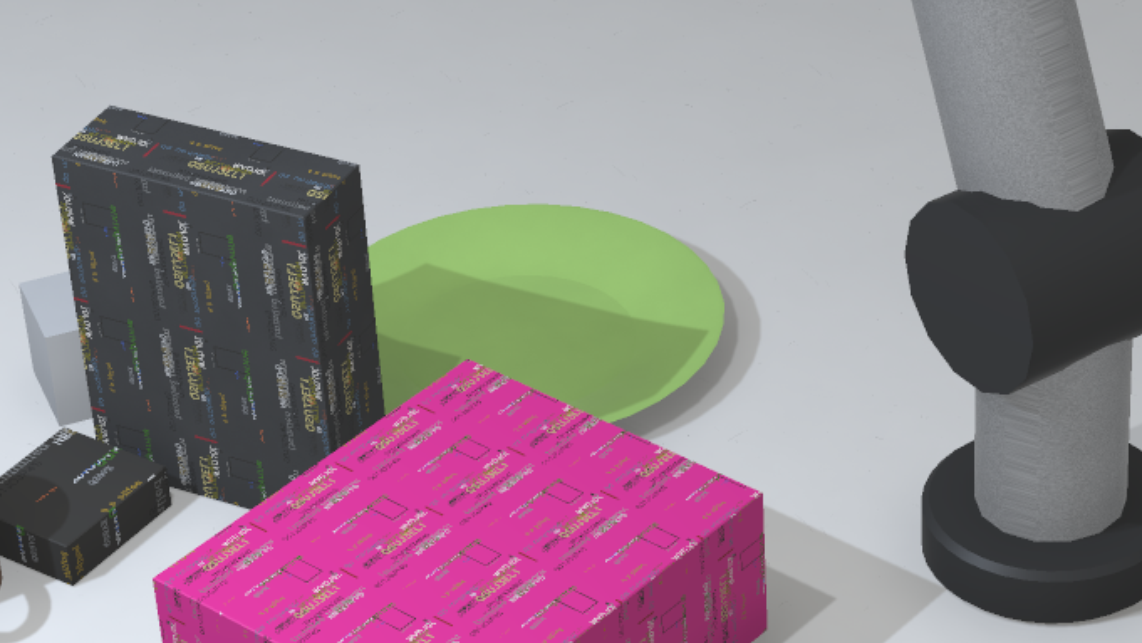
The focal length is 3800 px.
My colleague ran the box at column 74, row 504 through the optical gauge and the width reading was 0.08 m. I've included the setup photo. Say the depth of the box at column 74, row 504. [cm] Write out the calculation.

True size ≈ 8.0 cm (given)
Edge pixels: (5, 556), (131, 453)
Size in pixels = √((131 - 5)² + (556 - 453)²) = 163 px
Distance = focal length × true size / size in pixels = 3800 × 8.0 / 163 = 186.5 cm
